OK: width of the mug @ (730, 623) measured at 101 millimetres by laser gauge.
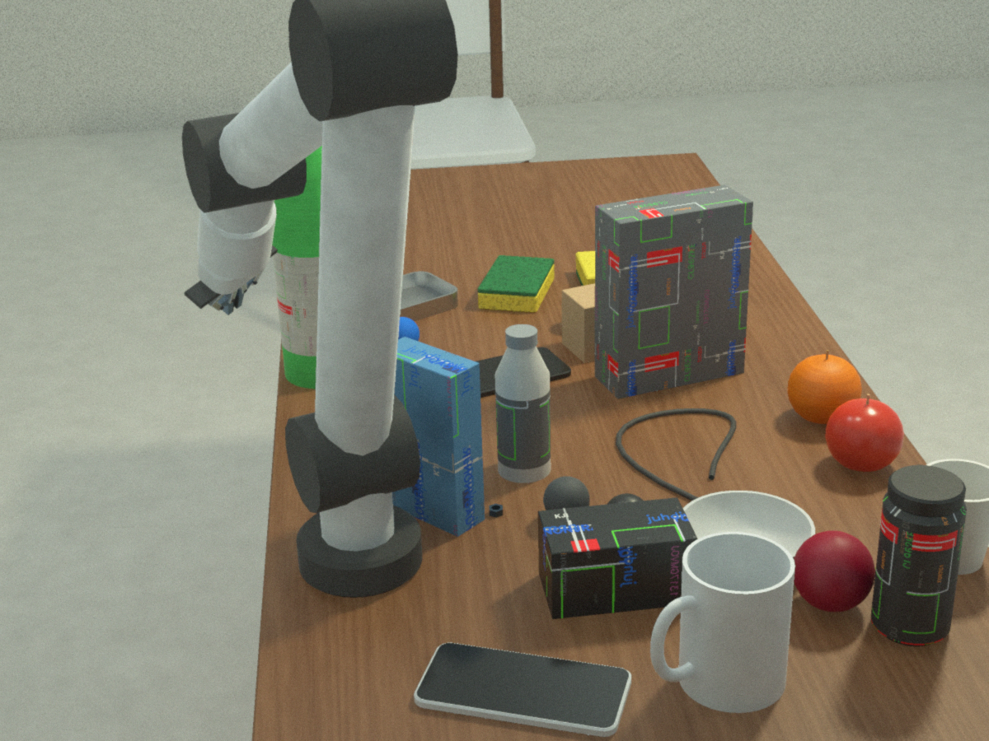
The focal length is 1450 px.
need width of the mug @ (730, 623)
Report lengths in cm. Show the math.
True size: about 10.1 cm (from the question)
So the width is 10.1 cm.
